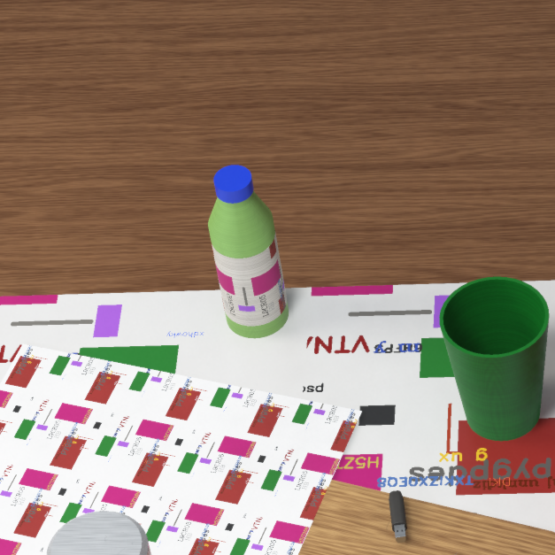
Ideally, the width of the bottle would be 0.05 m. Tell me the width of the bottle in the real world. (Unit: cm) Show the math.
Distance ≈ 226.4 cm
Endpoints: (214, 257), (277, 245)
Size in the image = √((277 − 214)² + (257 − 245)²) = 64 px
Focal length ≈ 2830 px
Real size = distance × size in the image / focal length = 226.4 × 64 / 2830 = 5.1 cm
